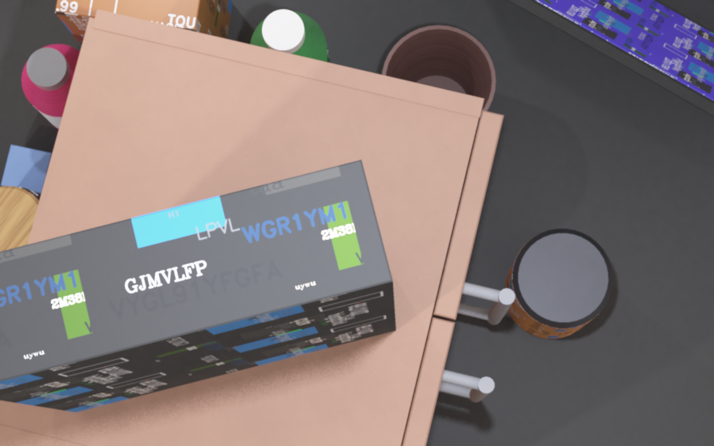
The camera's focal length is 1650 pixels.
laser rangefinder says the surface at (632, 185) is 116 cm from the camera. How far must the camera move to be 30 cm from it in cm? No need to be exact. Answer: 86 cm
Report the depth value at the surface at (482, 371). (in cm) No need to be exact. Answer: 114 cm
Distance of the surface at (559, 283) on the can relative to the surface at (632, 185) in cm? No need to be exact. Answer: 14 cm
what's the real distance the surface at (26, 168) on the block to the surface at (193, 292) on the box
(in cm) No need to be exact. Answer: 52 cm
